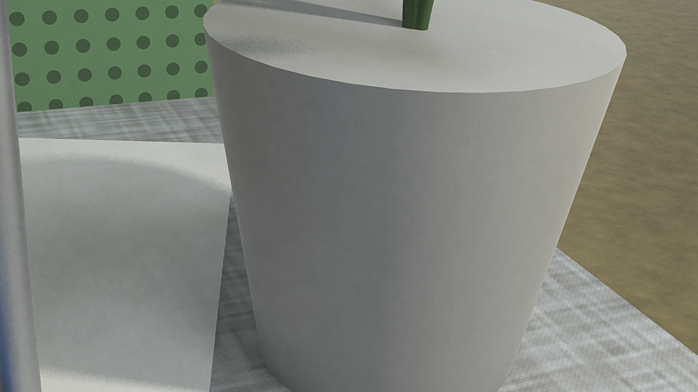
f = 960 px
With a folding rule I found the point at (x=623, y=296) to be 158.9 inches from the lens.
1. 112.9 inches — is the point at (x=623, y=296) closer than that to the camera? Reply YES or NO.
NO
